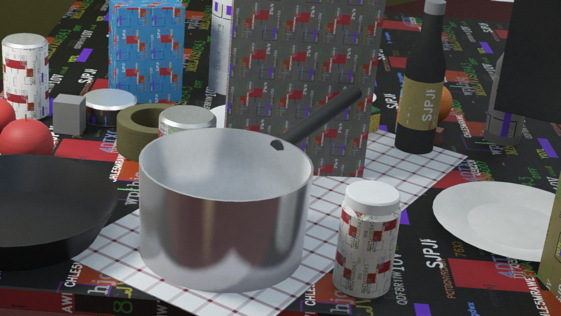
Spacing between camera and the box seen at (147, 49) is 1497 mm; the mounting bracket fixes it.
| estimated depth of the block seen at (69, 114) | 1383 mm. |
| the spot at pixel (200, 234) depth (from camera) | 1009 mm. |
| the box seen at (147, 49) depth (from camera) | 1497 mm. |
